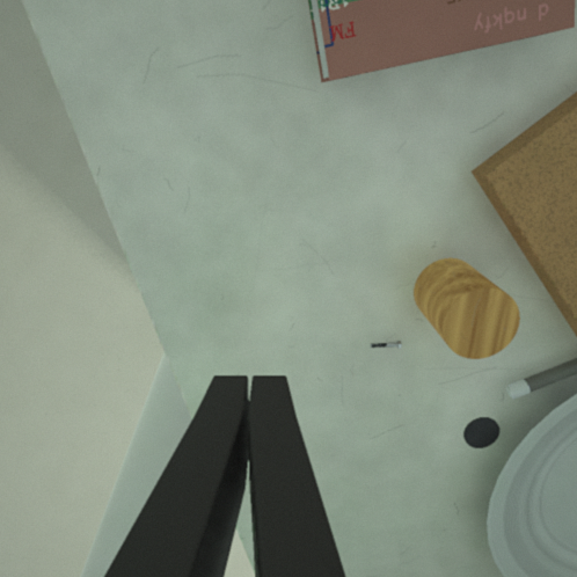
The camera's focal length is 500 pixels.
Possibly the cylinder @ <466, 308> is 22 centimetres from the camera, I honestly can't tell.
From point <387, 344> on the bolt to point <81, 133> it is 22 centimetres.
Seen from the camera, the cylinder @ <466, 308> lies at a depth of 26 centimetres.
